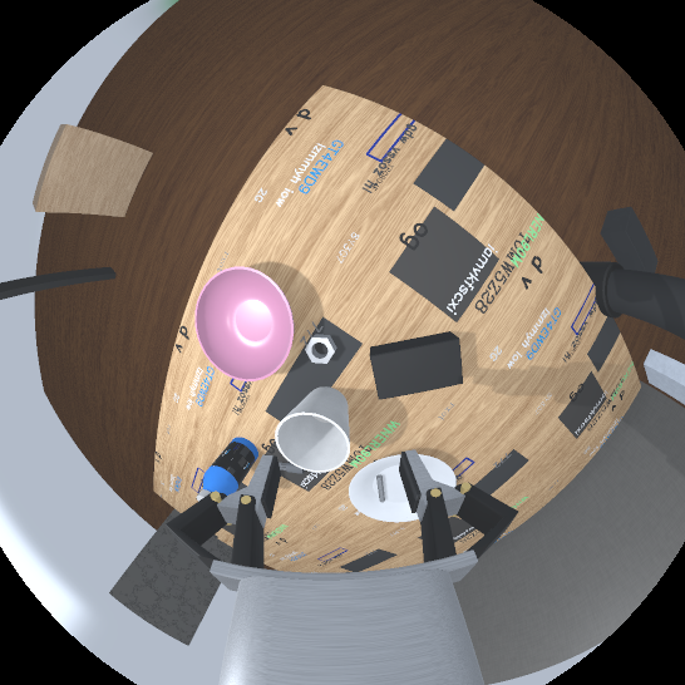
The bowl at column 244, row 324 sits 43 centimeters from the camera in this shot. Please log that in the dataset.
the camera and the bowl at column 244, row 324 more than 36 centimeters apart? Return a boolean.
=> true
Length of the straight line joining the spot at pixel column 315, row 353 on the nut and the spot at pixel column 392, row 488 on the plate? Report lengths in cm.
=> 36 centimeters
